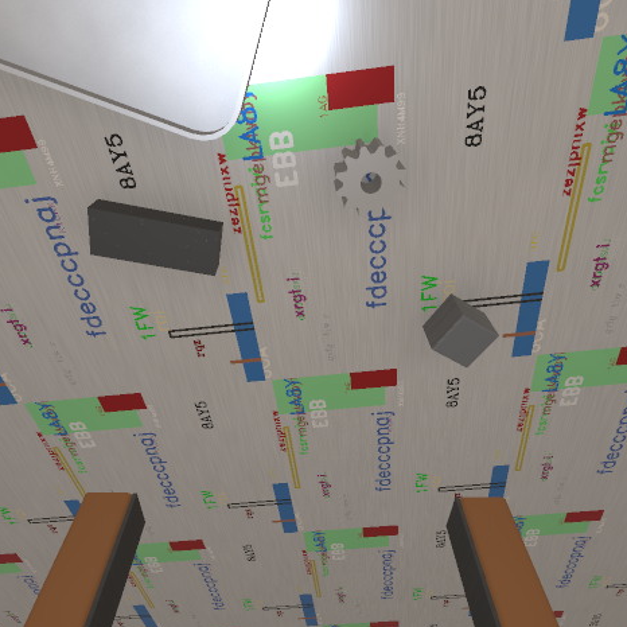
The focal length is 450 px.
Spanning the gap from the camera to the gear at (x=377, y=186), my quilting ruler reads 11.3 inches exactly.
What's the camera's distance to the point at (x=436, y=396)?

The camera is 15.8 inches from the point at (x=436, y=396).

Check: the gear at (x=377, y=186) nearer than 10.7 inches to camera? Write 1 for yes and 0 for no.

0

